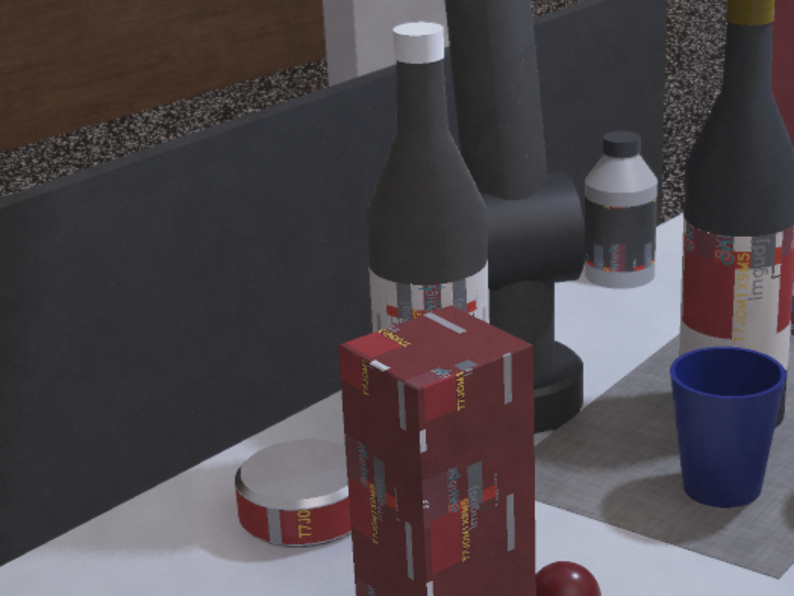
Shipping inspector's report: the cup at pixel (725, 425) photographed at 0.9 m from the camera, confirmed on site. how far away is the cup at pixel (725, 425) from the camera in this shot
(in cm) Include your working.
Depth = 90.0 cm (given)
No estimate is needed, so the answer is 90.0 cm.
